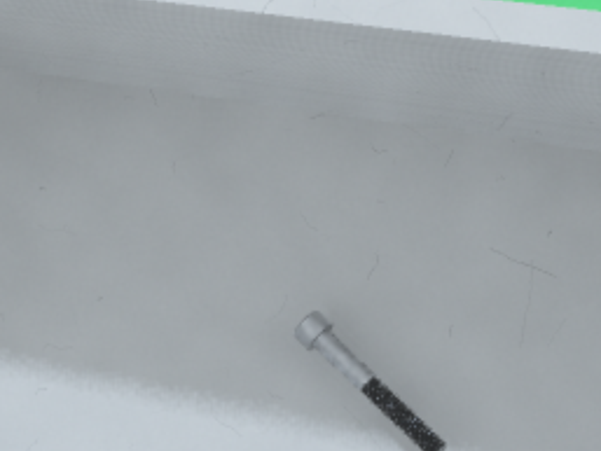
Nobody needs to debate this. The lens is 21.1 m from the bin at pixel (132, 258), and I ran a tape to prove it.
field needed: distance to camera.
About 21.1cm, going by the photo. Is 21.1 m a typo?
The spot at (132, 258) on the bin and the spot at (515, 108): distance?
About 7.7cm
